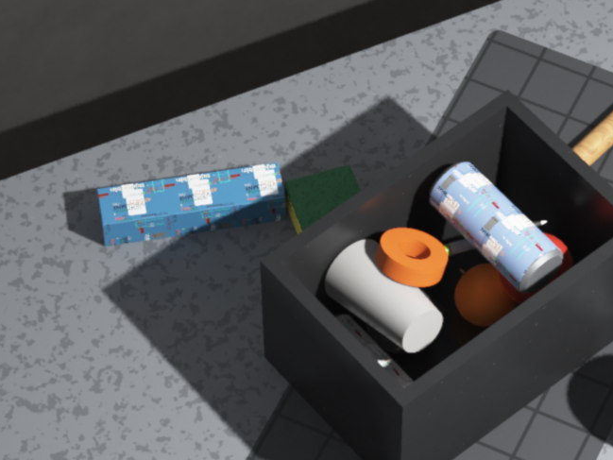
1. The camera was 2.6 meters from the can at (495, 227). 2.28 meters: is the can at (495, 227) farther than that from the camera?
Yes
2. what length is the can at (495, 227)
0.14 meters
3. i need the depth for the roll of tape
2.64 meters
